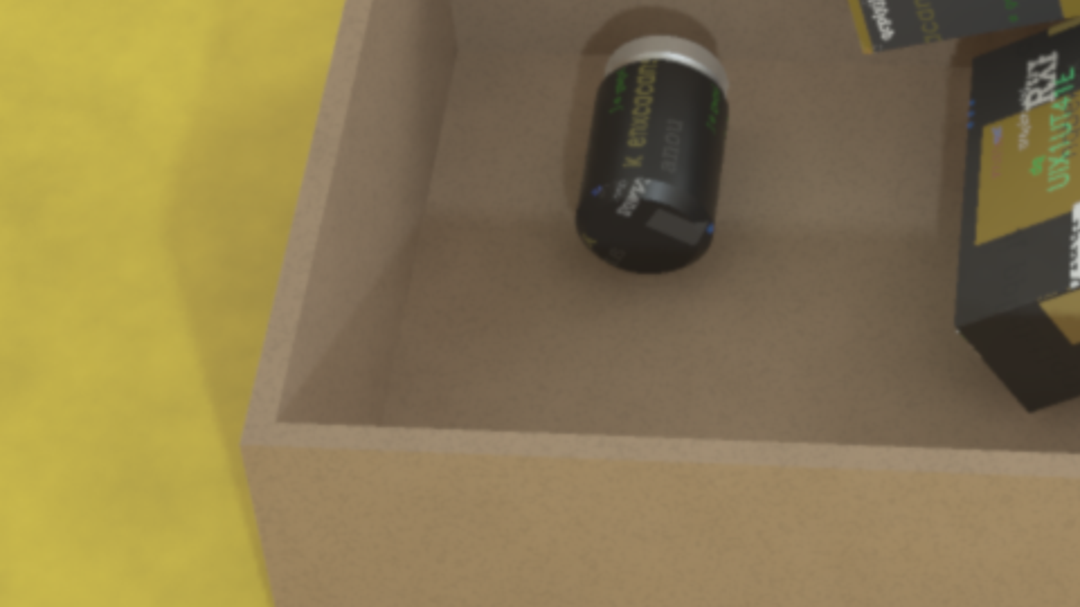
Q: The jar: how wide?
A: The jar: about 0.06 m.
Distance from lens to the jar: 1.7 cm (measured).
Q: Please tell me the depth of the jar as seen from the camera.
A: It looks closer to 1.71 m, so I'd double-check that 1.7 cm.
